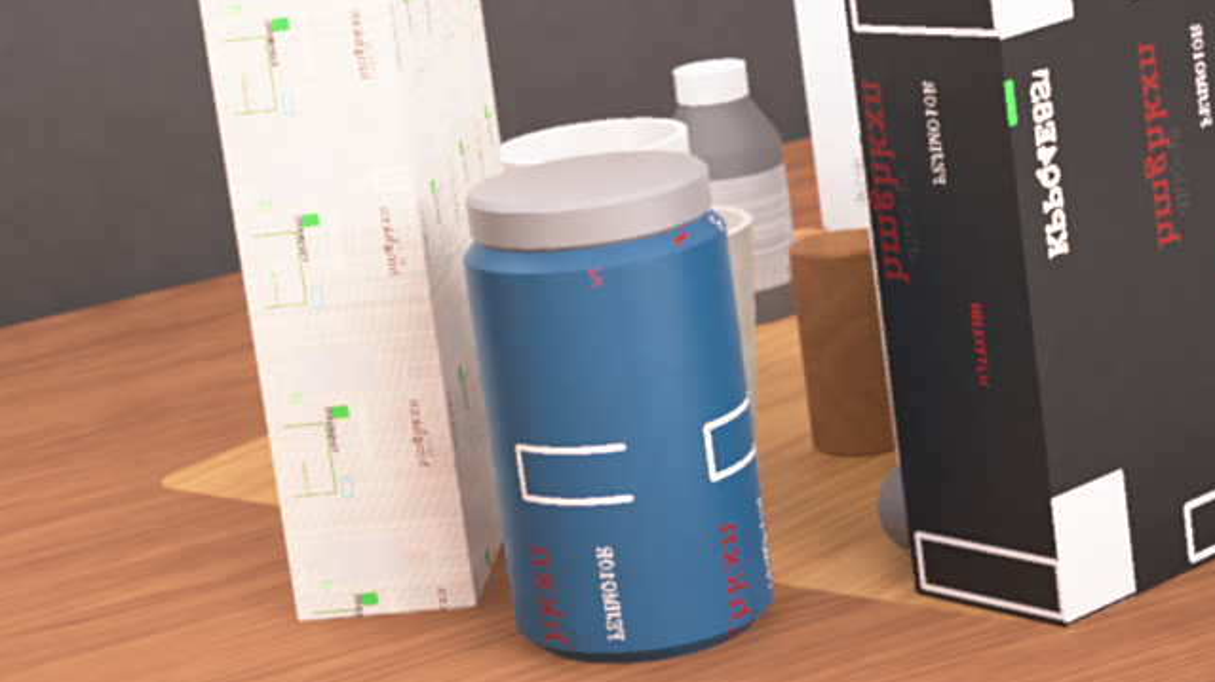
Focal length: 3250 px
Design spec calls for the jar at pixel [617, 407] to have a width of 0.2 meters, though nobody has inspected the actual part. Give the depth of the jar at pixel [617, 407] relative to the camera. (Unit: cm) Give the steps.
Real size ≈ 8.0 cm
Opposite edges: (488, 426), (746, 389)
Size in the image = √((746 − 488)² + (426 − 389)²) = 261 px
Distance = focal length × real size ÷ size in the image = 3250 × 8.0 ÷ 261 = 99.6 cm
